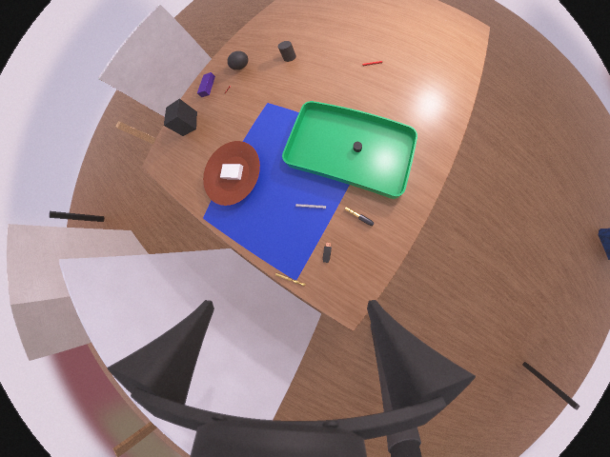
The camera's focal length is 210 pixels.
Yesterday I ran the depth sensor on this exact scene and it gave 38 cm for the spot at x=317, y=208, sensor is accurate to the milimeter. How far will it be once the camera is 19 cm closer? 19 cm.
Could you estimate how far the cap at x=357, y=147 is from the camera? 35.1 cm.
